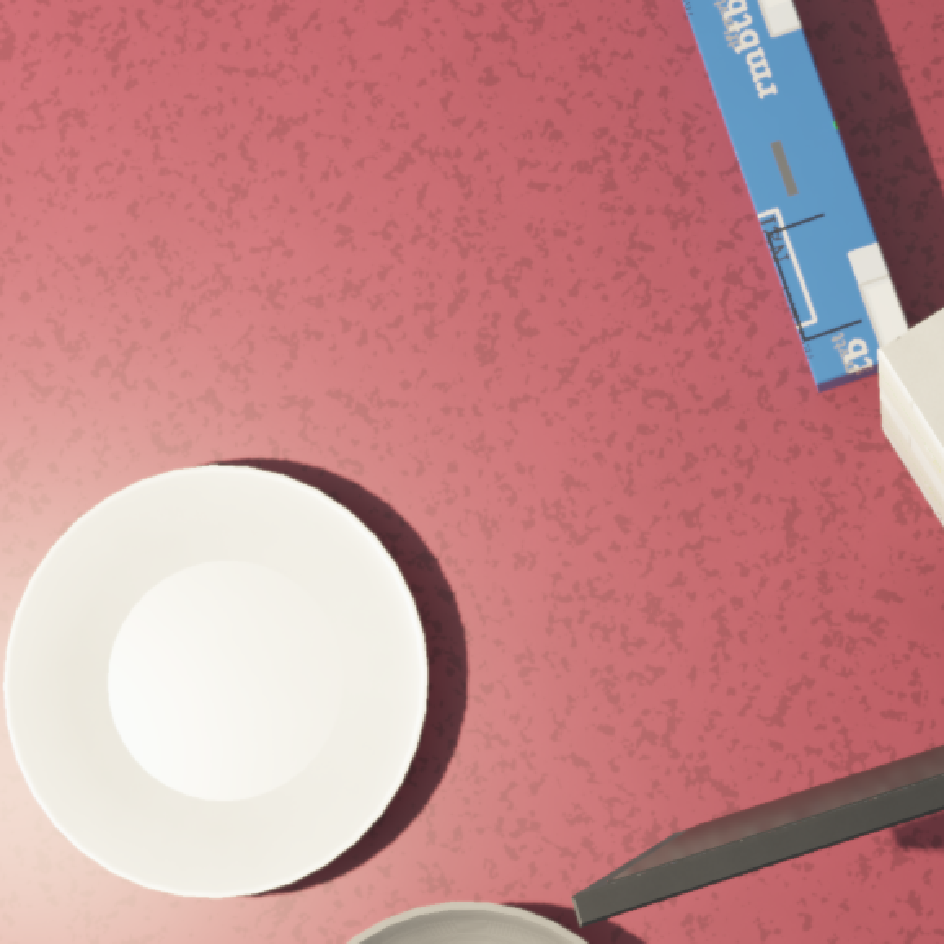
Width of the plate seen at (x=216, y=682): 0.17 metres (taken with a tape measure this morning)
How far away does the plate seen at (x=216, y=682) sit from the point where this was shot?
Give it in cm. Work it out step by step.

True size ≈ 17.0 cm, as given
Endpoints: (5, 682), (426, 682)
Size in the image = 426 - 5 = 421 px
Focal length ≈ 3010 px
Distance from the camera = focal length · true size / size in the image = 3010 · 17.0 / 421 = 121.5 cm
